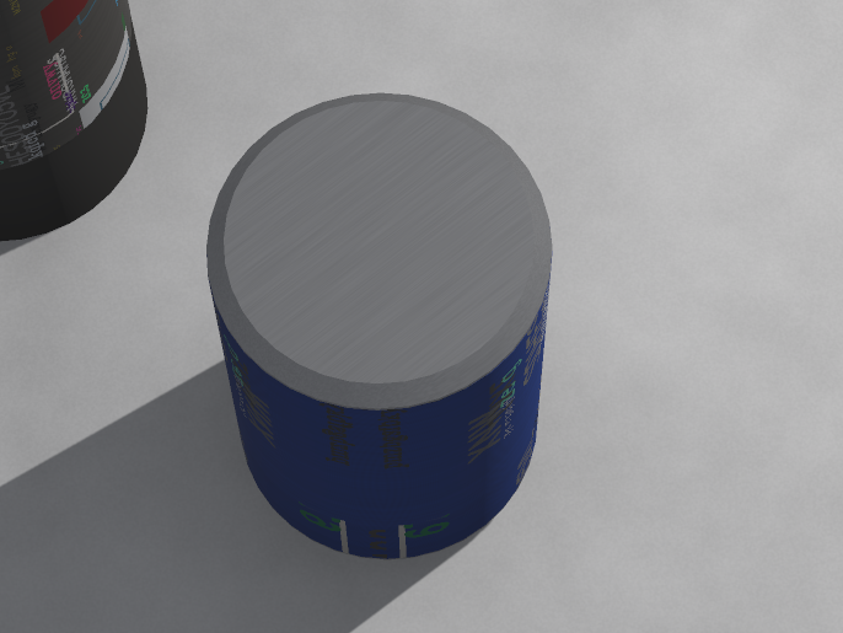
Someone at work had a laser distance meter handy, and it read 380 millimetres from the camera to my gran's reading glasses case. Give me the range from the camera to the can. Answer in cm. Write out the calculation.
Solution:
Actual size ≈ 7.2 cm
Opposite edges: (216, 312), (544, 339)
Size in the image = √((544 - 216)² + (339 - 312)²) = 329 px
Focal length ≈ 2700 px
Distance = focal length × actual size / size in the image = 2700 × 7.2 / 329 = 59.1 cm
